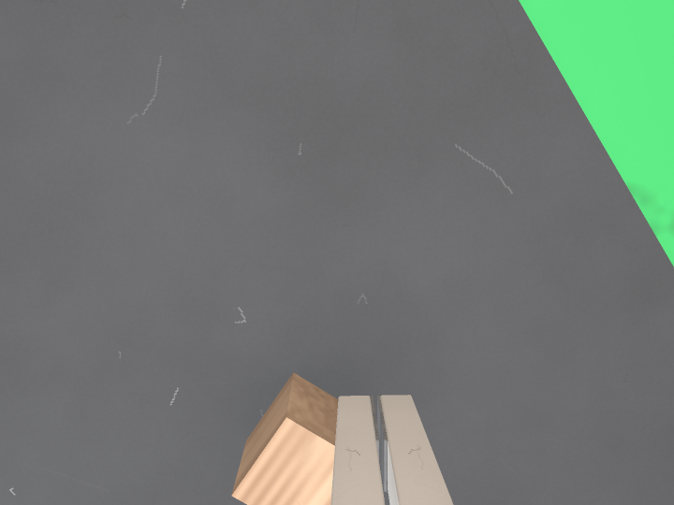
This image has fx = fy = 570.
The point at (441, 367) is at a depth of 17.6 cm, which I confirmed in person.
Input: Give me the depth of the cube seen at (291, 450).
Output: The distance between the lens and the cube seen at (291, 450) is 15.1 cm.
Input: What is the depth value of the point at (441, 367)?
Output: The distance from the camera to the point at (441, 367) is 17.6 cm.
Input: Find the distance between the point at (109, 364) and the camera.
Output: The point at (109, 364) sits 17.5 cm from the camera.
